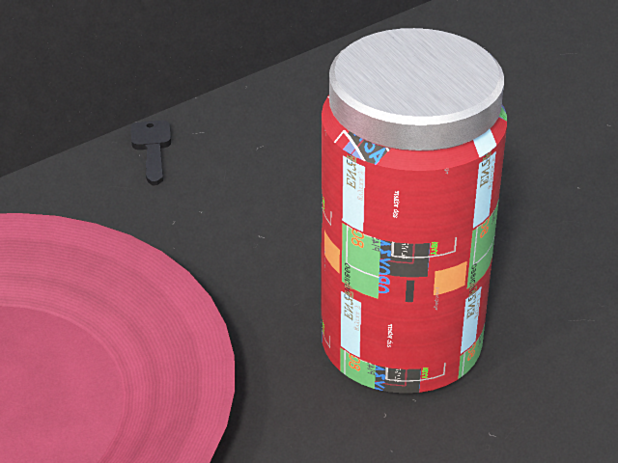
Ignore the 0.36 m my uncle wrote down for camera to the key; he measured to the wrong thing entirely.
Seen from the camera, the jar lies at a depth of 0.47 m.
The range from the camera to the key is 0.68 m.
